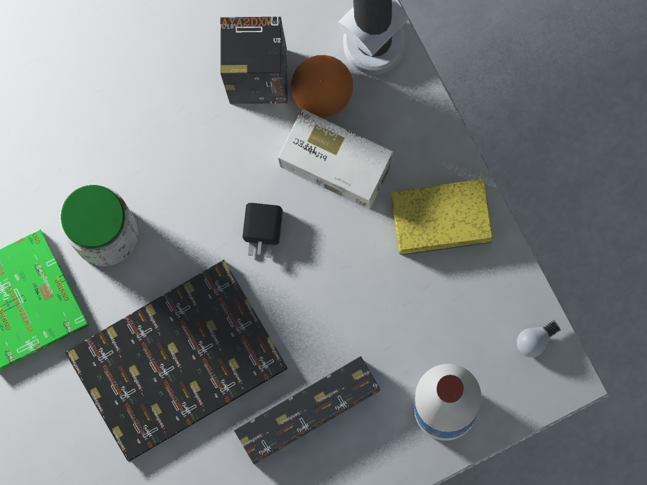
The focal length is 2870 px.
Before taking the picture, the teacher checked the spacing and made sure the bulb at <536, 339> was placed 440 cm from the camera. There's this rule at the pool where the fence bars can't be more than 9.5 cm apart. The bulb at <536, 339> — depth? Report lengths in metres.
That's 4.4m.
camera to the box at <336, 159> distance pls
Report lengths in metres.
4.4m from the camera.
